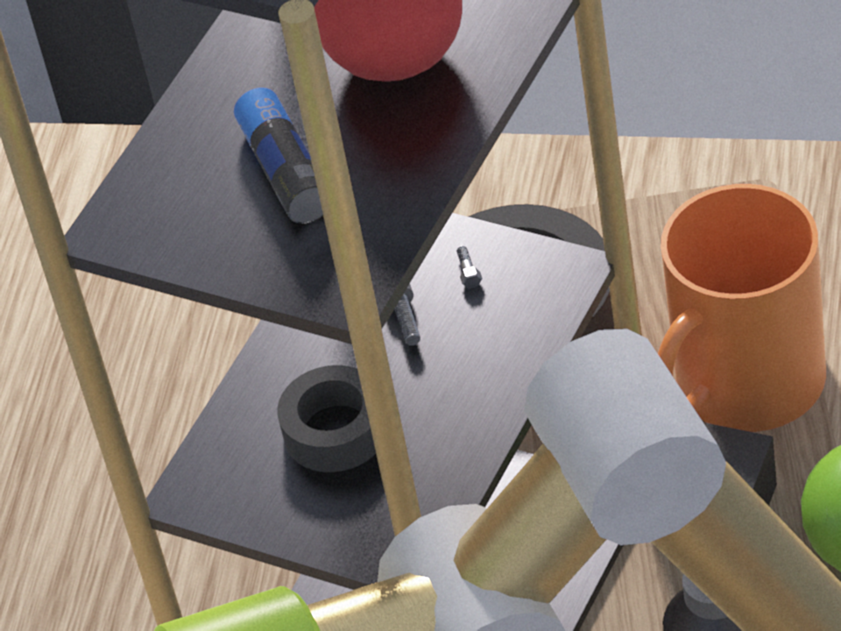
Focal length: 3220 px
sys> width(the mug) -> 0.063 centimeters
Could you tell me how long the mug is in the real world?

Approximately 14 centimeters

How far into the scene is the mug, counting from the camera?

Approximately 172 centimeters

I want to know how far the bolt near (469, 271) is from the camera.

Approximately 161 centimeters

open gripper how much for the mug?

That 0.063 centimeters doesn't fit this picture. I'd estimate 8 centimeters.

